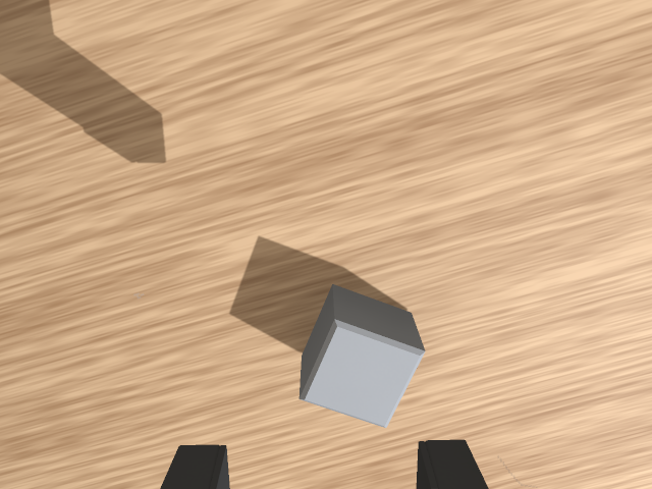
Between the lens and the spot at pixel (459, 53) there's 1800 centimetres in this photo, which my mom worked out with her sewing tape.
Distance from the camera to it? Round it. I think there's been a mix-up: it looks like 18 centimetres, not 1800 centimetres.
